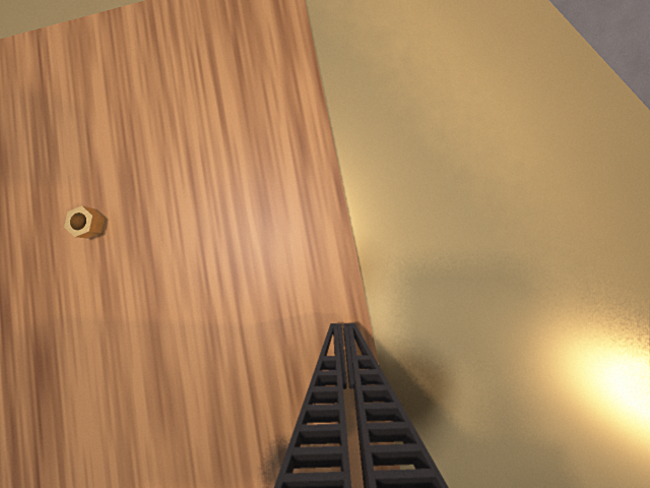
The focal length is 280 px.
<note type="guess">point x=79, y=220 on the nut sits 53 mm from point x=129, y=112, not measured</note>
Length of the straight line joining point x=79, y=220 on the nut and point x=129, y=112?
58 mm

